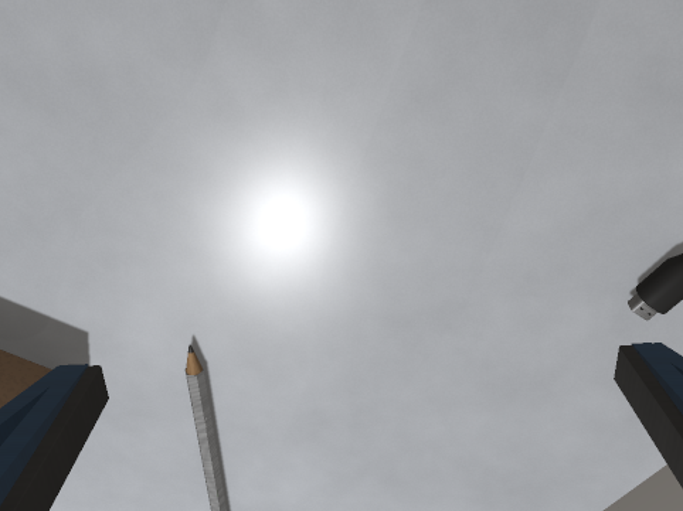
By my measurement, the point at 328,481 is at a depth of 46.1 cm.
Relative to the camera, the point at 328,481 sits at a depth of 46.1 cm.
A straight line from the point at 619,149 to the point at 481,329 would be 12.6 cm long.
